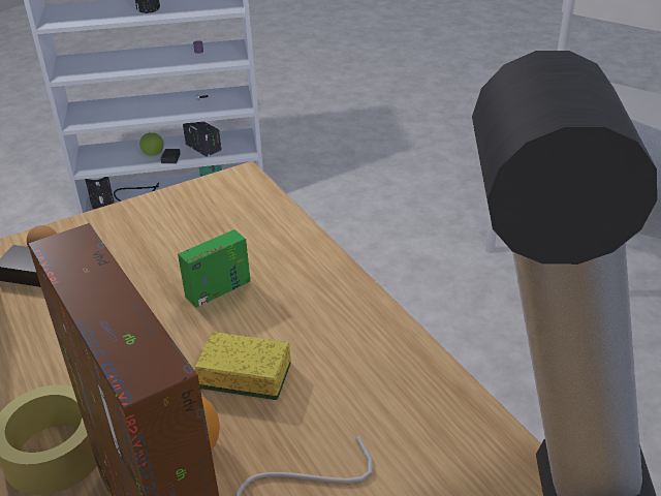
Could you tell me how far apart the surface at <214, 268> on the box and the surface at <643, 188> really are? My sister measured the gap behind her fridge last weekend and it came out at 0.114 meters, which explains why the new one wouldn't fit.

The direct distance between the surface at <214, 268> on the box and the surface at <643, 188> works out to 0.663 meters.

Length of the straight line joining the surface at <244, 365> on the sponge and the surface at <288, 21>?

As the crow flies, the surface at <244, 365> on the sponge to the surface at <288, 21> is 3.515 meters.

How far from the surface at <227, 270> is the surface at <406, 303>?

The Euclidean distance from the surface at <406, 303> to the surface at <227, 270> measures 1.351 meters.

